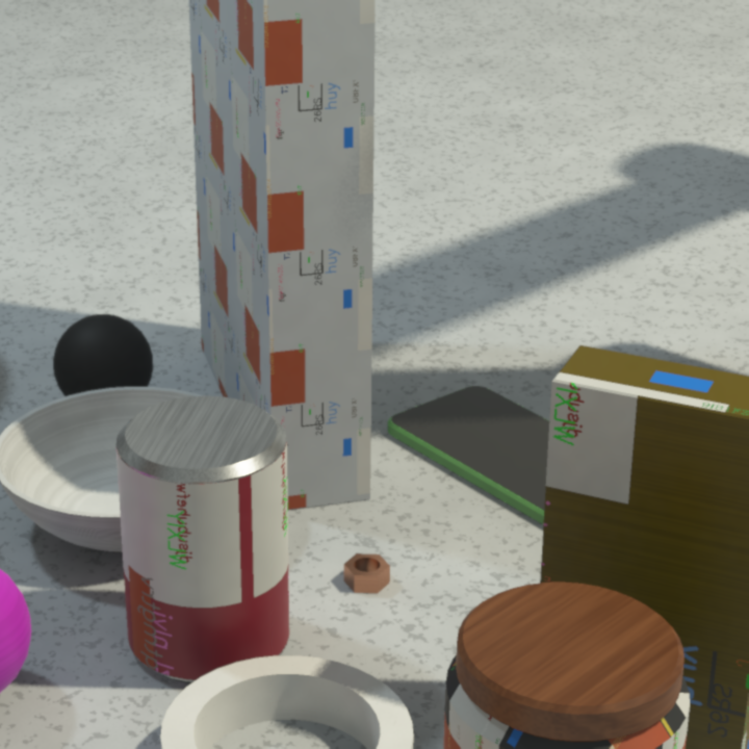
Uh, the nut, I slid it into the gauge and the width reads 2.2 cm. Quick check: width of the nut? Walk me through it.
Physical size ≈ 2.2 cm (from the question)
No estimate is needed, so the answer is 2.2 cm.
